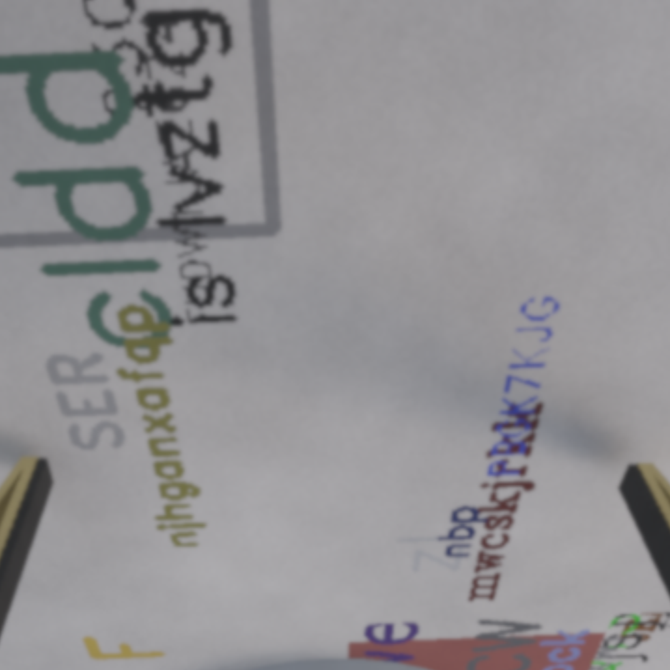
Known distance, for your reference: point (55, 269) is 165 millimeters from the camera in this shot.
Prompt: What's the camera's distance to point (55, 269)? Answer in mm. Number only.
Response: 165

